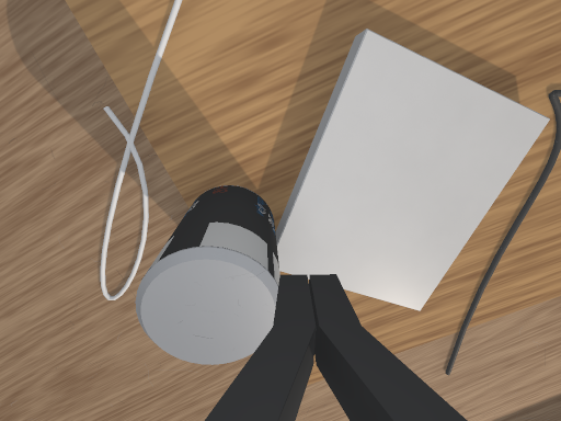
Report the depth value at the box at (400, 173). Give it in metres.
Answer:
0.207
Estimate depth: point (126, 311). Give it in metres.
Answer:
0.267
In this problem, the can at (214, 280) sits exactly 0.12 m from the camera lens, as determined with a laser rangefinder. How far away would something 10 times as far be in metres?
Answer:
1.2
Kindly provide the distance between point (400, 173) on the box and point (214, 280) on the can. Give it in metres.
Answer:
0.144
